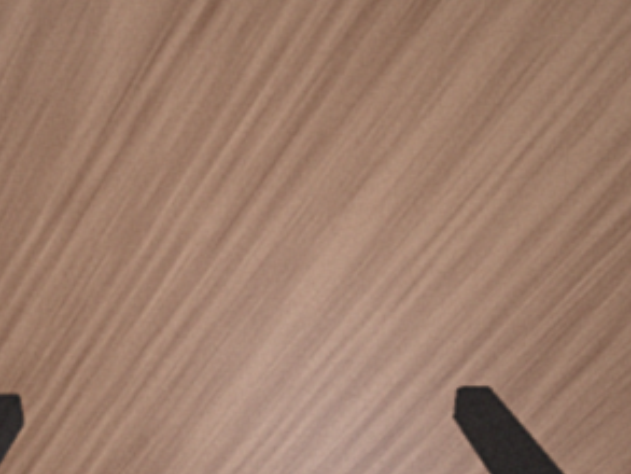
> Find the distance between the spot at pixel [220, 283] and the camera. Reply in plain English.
Estimated at 22.3 cm.
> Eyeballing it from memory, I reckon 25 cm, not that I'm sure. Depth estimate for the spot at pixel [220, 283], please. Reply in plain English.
Its depth is about 22.3 cm.
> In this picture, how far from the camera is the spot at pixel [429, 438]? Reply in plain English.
About 27.4 cm.
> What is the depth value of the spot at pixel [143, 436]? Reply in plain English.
Approximately 24.7 cm.
